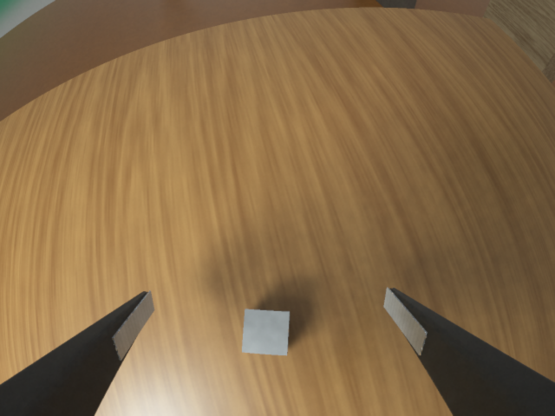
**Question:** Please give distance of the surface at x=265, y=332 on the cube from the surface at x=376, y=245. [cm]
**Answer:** Approximately 7.9 cm

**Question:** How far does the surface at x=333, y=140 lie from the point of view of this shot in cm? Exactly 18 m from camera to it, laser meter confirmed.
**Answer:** I think there's been a mix-up: it looks like 18.2 cm, not 18 m.

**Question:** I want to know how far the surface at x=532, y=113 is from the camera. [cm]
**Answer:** Approximately 19.4 cm

